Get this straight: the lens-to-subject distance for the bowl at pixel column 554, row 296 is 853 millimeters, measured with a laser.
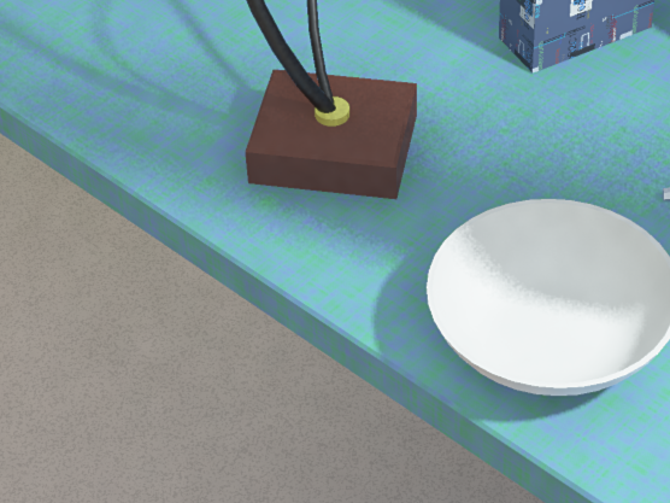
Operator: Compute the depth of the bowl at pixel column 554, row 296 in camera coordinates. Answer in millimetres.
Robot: 853 millimeters
